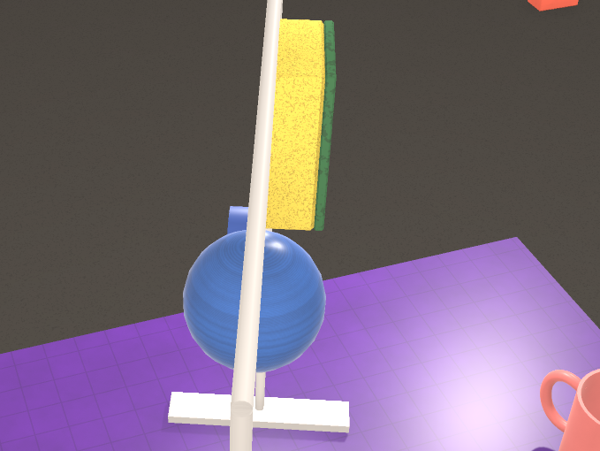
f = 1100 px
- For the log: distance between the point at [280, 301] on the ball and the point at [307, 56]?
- Roughly 0.199 meters.
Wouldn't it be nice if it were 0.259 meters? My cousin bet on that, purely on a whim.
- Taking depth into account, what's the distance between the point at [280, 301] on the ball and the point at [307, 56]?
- Roughly 0.199 meters.
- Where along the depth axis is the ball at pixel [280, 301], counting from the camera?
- Roughly 0.48 meters.
